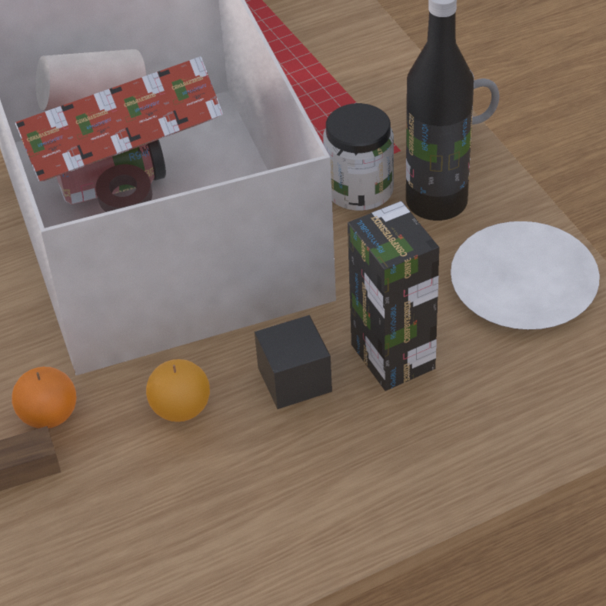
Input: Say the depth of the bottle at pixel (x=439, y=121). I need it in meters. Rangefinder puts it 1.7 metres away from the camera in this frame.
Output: 1.7 metres.
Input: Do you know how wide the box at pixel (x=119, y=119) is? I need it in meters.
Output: About 0.07 metres.
